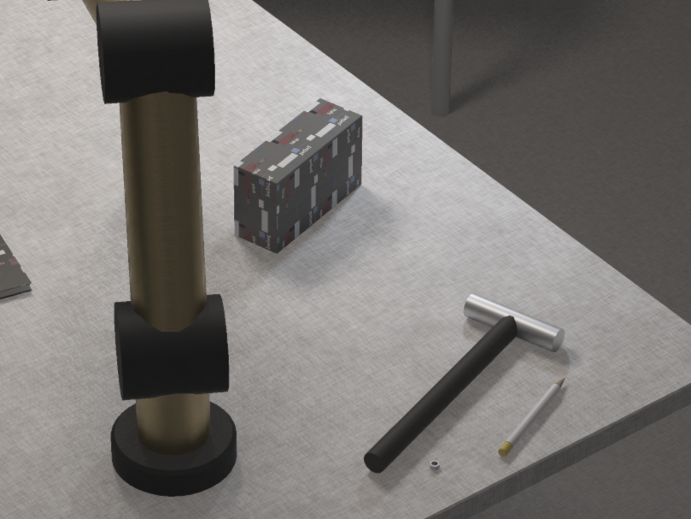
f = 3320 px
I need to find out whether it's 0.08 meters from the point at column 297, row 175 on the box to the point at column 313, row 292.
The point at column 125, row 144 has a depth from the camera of 3.2 meters.
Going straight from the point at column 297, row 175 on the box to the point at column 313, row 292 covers 0.13 meters.
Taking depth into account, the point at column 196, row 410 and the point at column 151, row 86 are 0.35 meters apart.
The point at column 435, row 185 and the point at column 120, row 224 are 0.36 meters apart.
